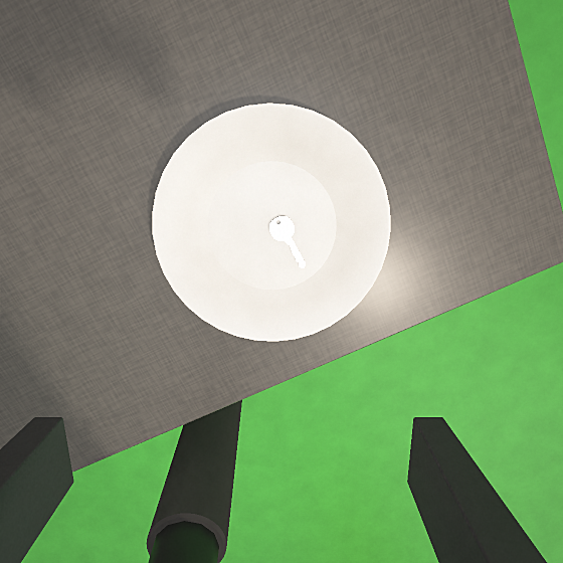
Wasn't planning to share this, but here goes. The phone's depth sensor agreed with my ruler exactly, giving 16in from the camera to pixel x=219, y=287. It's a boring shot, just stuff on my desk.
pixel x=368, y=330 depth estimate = 17in
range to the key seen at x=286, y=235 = 16in
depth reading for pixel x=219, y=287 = 16in
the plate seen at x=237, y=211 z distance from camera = 15in
